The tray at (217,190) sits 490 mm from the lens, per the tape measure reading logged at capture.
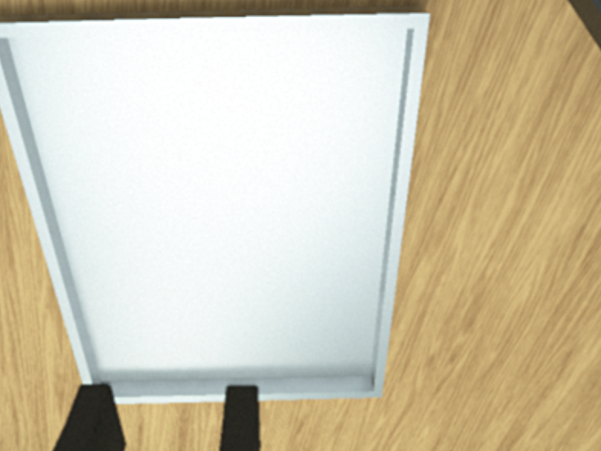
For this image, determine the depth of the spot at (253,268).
535 mm.

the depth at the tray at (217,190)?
490 mm.

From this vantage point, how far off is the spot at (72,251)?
515 mm.

